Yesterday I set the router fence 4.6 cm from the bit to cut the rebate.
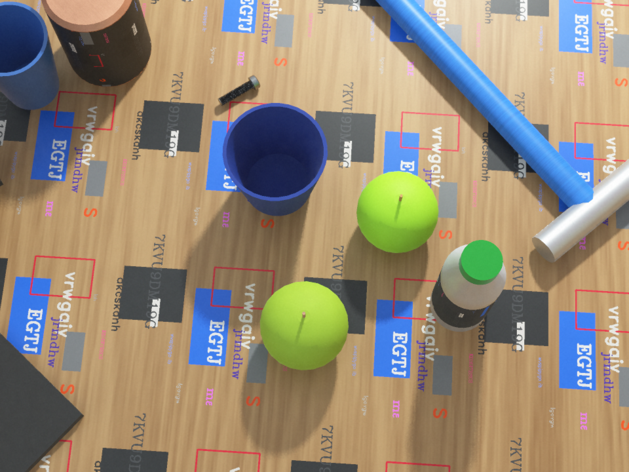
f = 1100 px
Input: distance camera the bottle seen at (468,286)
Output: 80.3 cm.
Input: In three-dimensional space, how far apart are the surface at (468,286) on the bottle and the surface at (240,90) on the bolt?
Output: 28.6 cm.
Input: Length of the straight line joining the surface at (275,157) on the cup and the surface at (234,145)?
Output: 6.4 cm.
